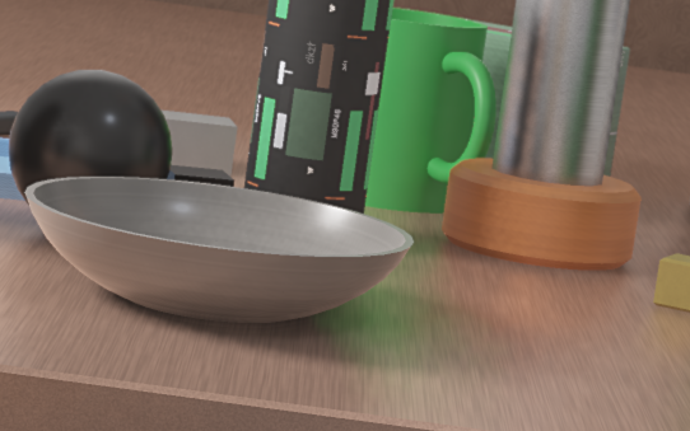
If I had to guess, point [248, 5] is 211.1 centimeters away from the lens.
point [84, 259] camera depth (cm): 93.9
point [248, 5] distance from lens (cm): 222.5
